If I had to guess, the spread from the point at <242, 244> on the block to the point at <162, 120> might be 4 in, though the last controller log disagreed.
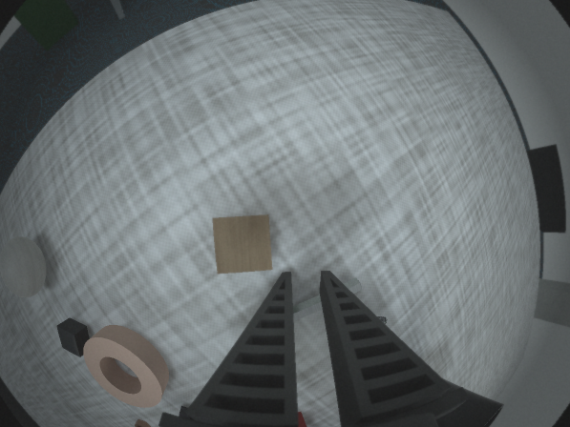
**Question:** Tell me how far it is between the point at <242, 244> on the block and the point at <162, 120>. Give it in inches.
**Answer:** I'd say 3.5 in.

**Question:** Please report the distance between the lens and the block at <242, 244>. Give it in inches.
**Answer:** About 3.5 in.

